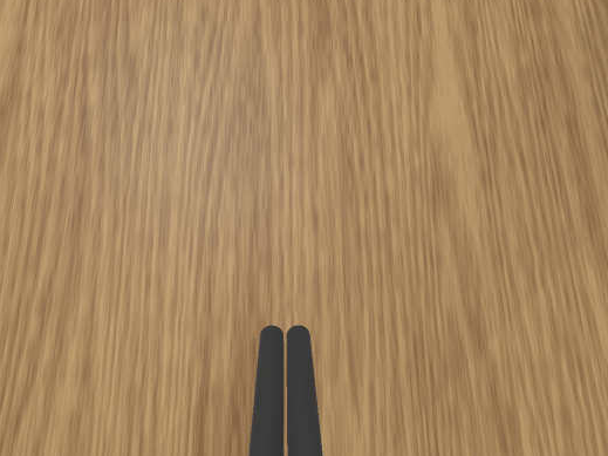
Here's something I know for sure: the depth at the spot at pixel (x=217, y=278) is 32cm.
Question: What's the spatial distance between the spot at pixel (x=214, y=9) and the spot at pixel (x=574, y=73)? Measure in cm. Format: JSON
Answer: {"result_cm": 27.6}

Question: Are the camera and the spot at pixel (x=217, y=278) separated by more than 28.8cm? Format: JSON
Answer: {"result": true}

